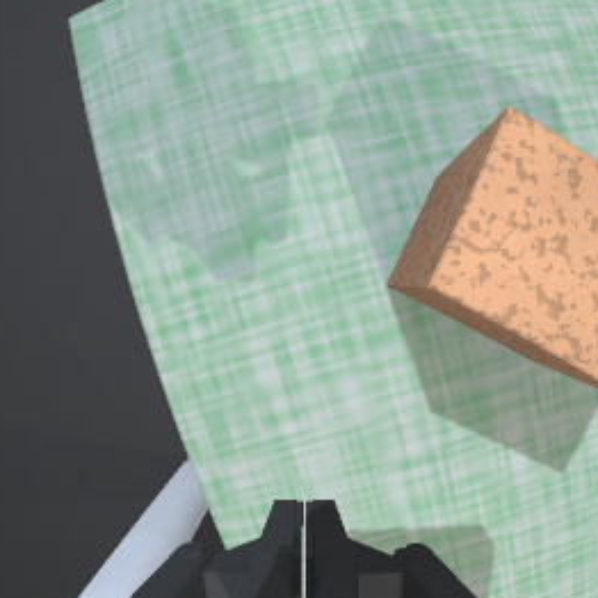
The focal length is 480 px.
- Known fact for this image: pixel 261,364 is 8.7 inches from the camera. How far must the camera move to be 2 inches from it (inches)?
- 6.7 inches
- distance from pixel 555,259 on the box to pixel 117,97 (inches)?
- about 8.4 inches
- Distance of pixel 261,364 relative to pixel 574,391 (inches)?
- about 6.1 inches
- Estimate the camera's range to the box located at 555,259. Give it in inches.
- about 4.6 inches
